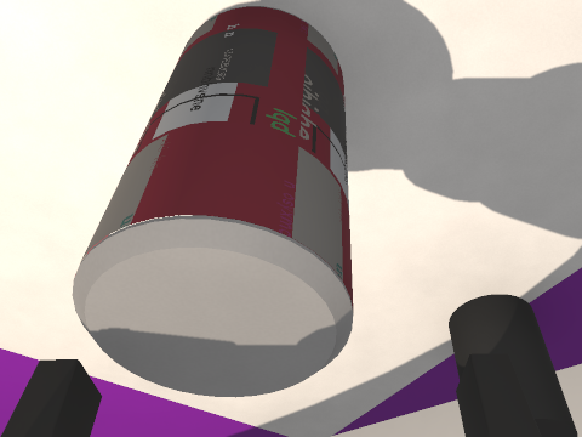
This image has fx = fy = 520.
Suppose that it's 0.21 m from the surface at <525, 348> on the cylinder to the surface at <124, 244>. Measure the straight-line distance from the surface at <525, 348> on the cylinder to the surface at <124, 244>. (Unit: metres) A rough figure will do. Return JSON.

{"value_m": 0.21}

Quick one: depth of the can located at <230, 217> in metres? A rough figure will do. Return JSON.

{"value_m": 0.1}

